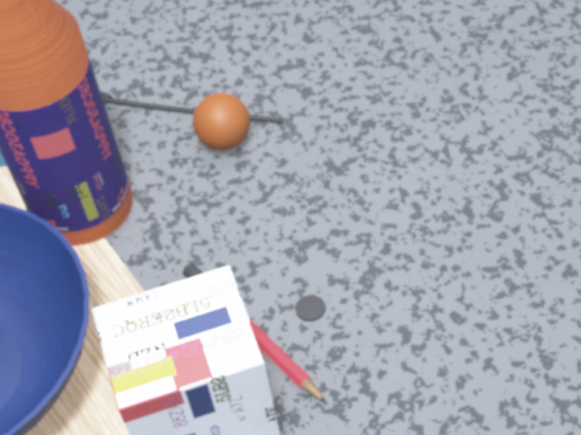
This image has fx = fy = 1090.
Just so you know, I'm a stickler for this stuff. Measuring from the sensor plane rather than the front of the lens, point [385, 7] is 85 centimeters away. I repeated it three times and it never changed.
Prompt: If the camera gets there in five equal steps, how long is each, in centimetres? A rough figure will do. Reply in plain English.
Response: That would be 17 centimeters.

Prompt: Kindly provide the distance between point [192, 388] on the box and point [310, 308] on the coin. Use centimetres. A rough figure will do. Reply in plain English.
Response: It comes to 17 centimeters.

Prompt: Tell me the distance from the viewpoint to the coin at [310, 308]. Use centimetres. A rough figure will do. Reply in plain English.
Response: The depth is 68 centimeters.

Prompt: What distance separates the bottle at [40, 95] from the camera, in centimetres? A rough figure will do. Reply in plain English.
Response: It's 62 centimeters away.

